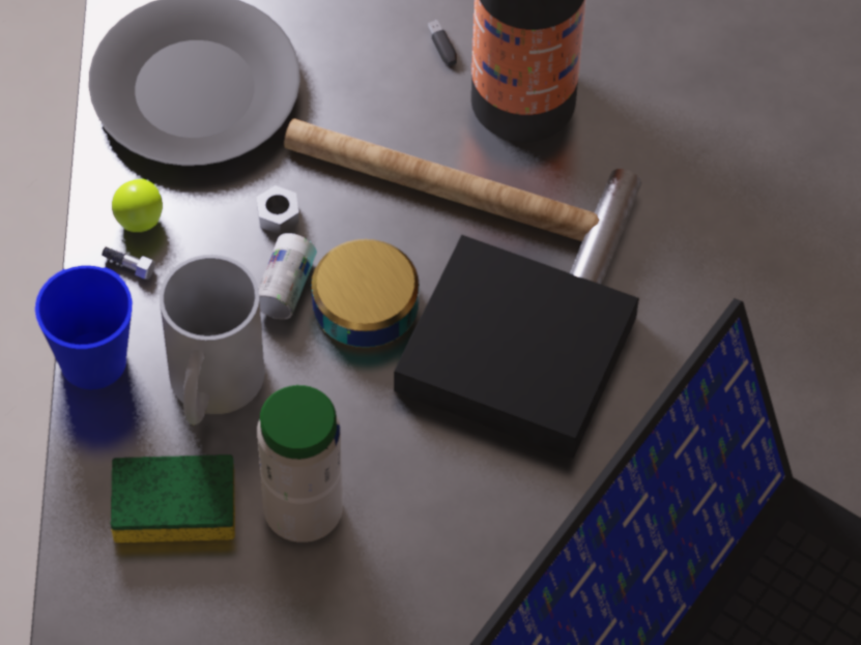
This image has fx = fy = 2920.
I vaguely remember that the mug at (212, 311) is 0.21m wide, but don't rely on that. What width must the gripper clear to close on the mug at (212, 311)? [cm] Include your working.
Distance from the camera ≈ 221.1 cm
Endpoints: (165, 343), (261, 331)
Size in pixels = sqrt((261 - 165)^2 + (343 - 331)^2) = 97 px
Physical size = distance from the camera * size in pixels / focal length = 221.1 * 97 / 2920 = 7.3 cm
